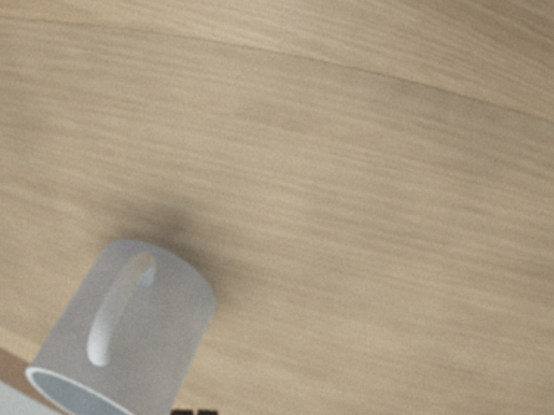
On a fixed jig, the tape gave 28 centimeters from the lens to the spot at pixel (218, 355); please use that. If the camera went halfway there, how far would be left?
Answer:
14 centimeters
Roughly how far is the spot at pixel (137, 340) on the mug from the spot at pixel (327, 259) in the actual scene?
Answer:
8.5 centimeters
